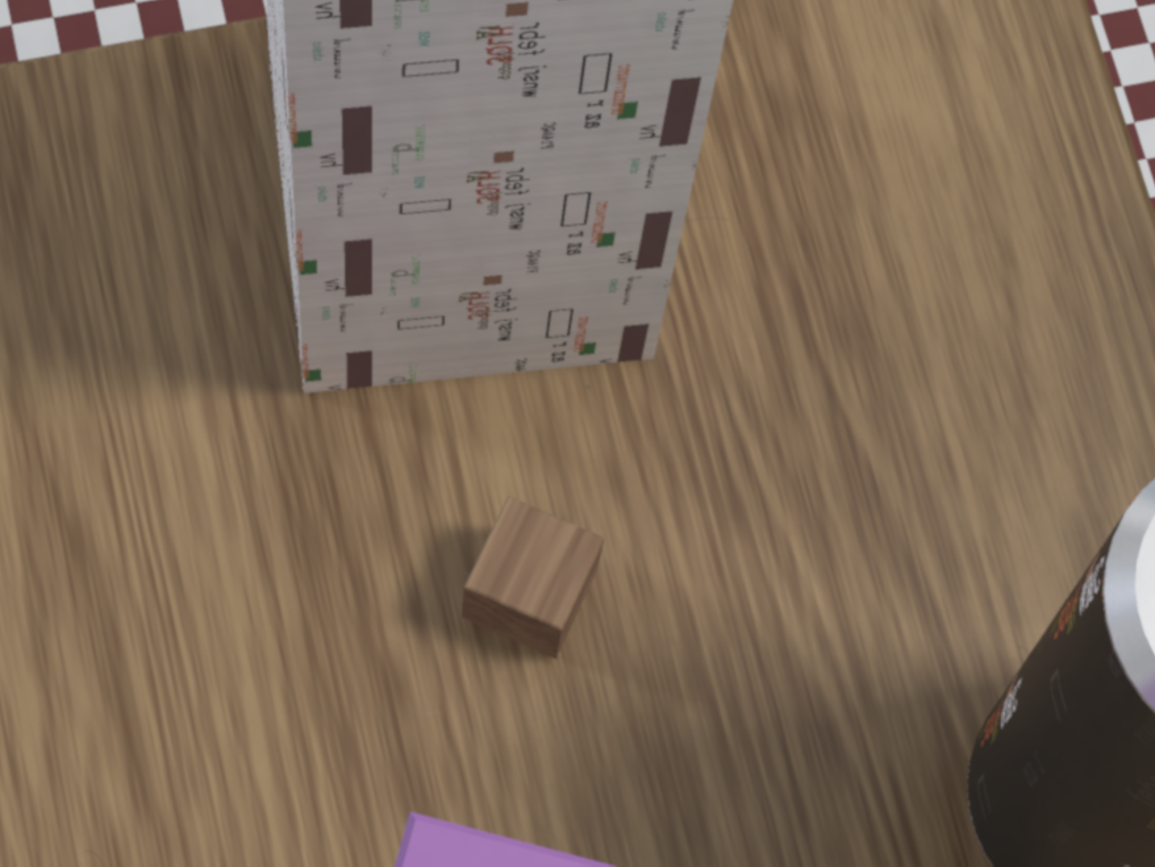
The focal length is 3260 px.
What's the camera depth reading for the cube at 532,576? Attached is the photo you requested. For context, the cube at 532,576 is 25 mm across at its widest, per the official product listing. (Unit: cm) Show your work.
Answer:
Actual size = 2.5 cm, as given
Opposite edges: (480, 554), (582, 599)
Size in pixels = sqrt((582 - 480)^2 + (599 - 554)^2) = 111 px
Depth = focal length * actual size / size in pixels = 3260 * 2.5 / 111 = 73.4 cm
